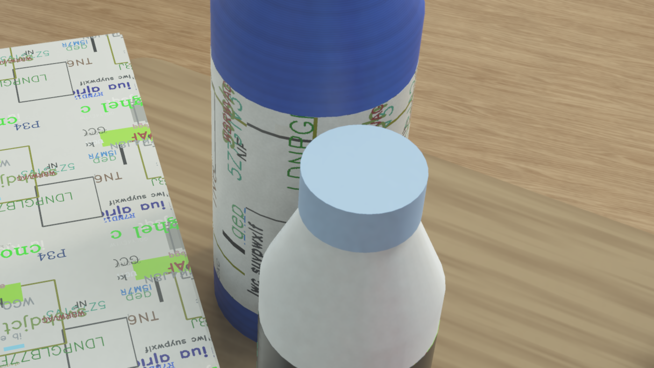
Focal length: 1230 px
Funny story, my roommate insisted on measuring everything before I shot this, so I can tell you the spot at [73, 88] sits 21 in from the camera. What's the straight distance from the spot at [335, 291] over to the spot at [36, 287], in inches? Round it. Approximately 6 in.
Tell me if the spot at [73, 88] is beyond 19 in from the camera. Yes.
